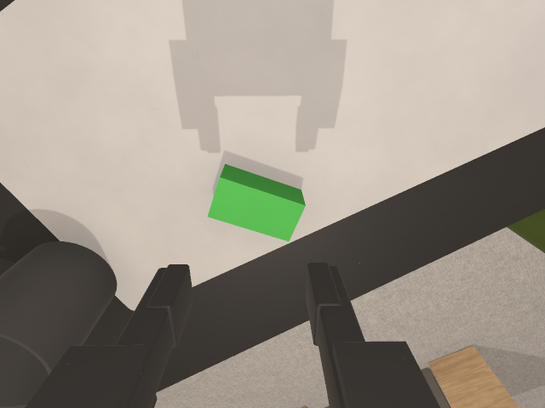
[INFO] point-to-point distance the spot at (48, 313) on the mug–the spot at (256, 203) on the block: 6.6 inches.
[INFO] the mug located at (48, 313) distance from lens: 8.3 inches.
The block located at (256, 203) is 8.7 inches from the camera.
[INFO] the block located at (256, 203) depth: 8.7 inches.
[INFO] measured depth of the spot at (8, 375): 9.2 inches.
